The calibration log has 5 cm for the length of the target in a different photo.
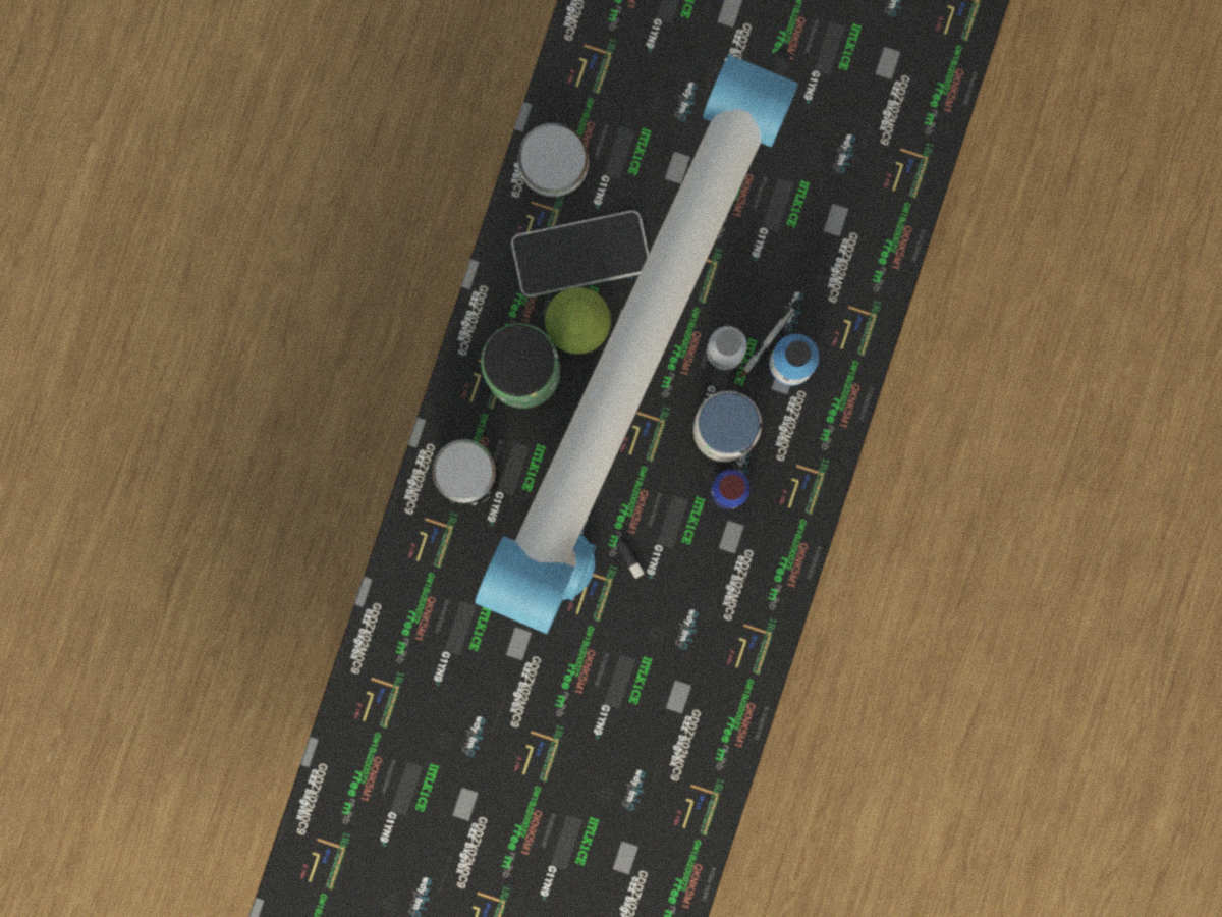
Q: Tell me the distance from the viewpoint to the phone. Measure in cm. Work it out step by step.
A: Real size ≈ 15.9 cm
Opposite edges: (516, 267), (644, 240)
Size in the image = √((644 - 516)² + (267 - 240)²) = 131 px
Focal length ≈ 2820 px
Distance from the camera = focal length × real size / size in the image = 2820 × 15.9 / 131 = 342.3 cm
